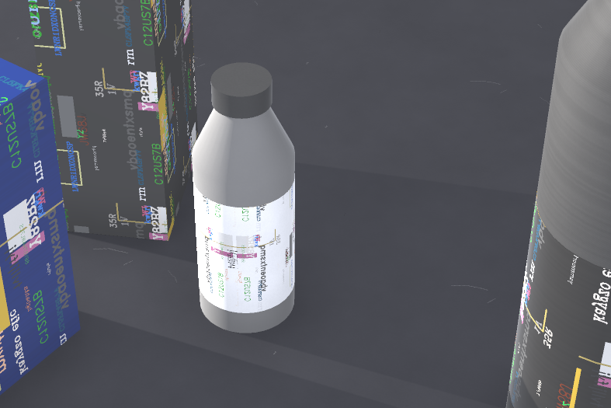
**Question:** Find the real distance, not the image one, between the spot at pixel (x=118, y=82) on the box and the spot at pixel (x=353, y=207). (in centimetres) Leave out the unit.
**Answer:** 17.3

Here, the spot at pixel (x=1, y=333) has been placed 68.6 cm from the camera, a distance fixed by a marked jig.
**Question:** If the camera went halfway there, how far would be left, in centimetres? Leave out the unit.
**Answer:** 34.3

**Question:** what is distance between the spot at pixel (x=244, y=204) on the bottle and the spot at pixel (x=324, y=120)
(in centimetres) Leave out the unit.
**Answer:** 22.2

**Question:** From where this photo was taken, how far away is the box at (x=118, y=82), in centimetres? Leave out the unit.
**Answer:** 73.4

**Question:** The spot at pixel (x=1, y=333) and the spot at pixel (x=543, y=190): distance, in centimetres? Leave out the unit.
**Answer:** 28.6

